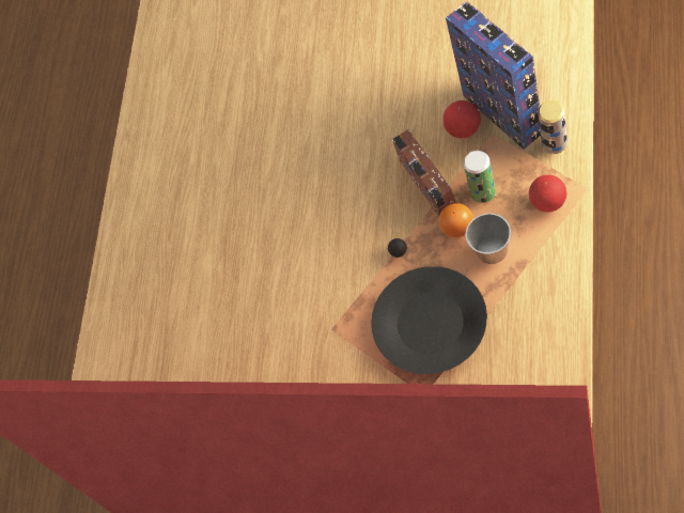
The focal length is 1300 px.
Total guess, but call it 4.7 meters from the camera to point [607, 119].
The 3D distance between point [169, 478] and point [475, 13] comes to 1.1 meters.
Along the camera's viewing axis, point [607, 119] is 3.6 meters out.
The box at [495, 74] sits 2.6 meters from the camera.
